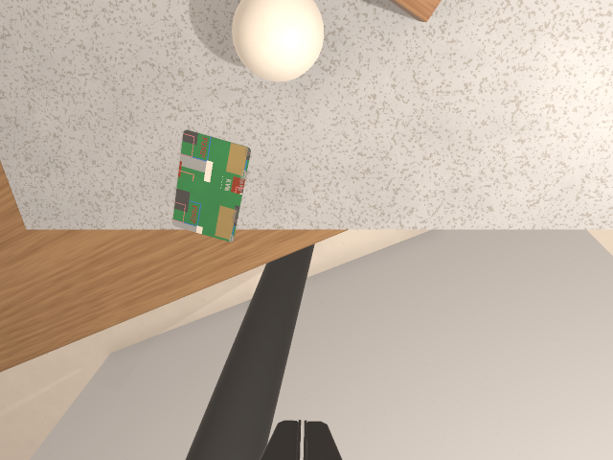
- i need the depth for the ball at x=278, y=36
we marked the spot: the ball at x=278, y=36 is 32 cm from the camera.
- 32 cm.
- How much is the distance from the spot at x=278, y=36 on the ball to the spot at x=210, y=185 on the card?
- 18.5 cm.
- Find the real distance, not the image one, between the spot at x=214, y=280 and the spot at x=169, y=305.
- 120.6 cm.
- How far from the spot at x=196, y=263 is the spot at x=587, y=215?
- 40.9 cm.
